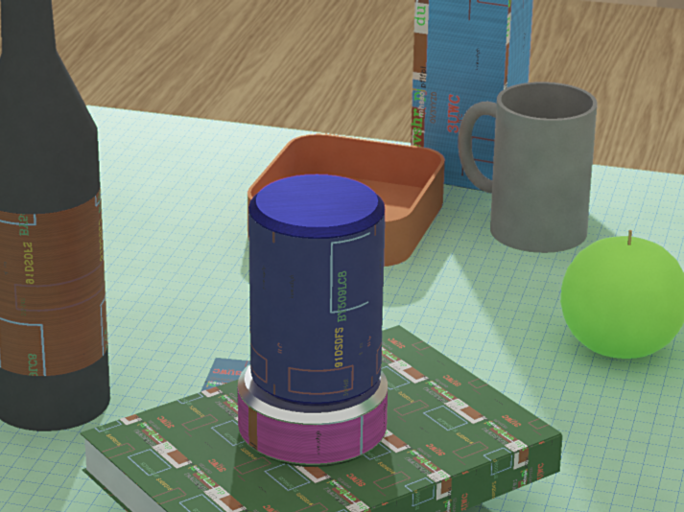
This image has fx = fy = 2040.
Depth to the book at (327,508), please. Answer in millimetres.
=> 1101
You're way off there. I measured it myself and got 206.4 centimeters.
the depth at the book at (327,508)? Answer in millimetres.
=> 2064
